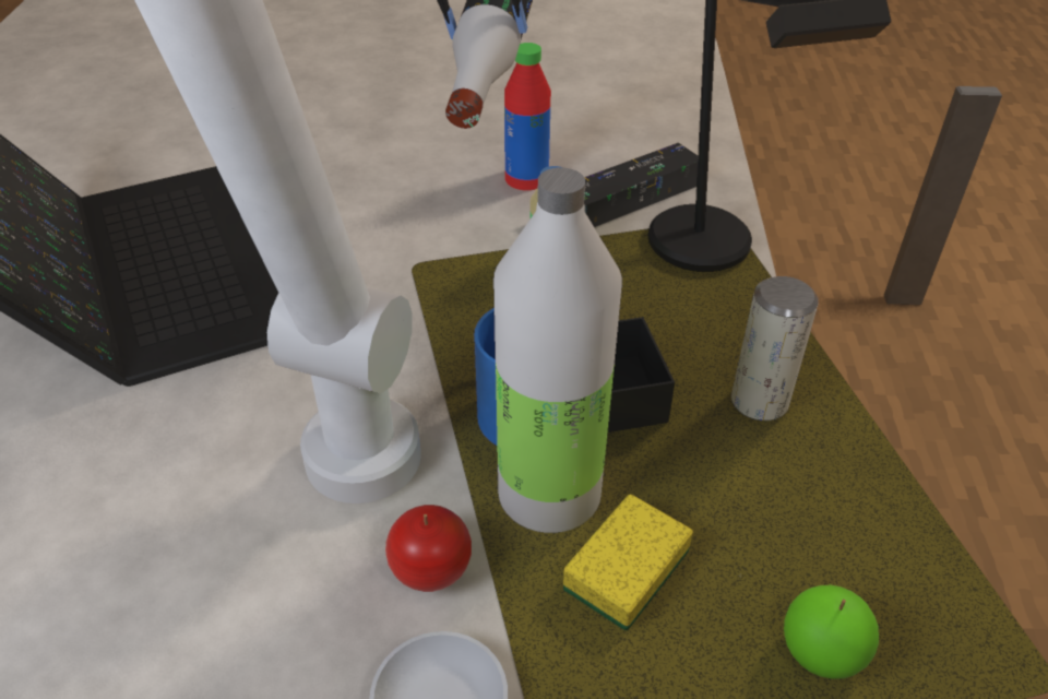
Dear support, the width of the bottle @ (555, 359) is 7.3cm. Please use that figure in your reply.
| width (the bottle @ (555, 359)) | 7.3cm |
